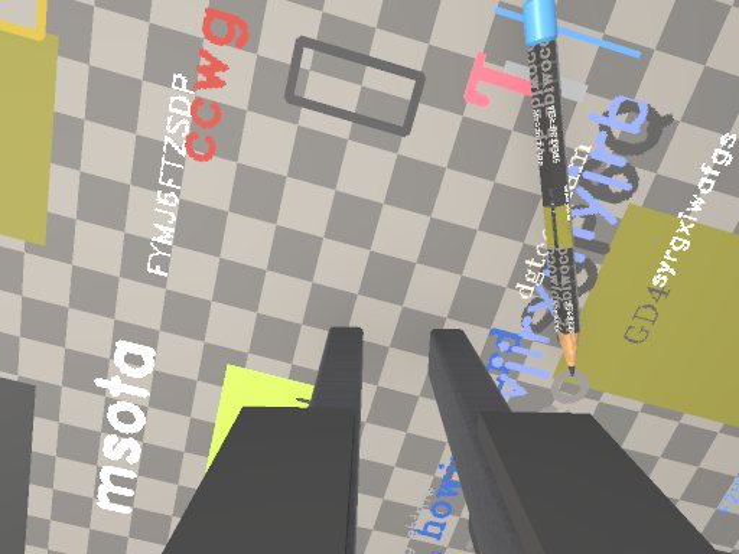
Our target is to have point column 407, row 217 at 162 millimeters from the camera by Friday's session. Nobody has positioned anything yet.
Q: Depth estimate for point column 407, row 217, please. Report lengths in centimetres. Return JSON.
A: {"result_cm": 13.4}
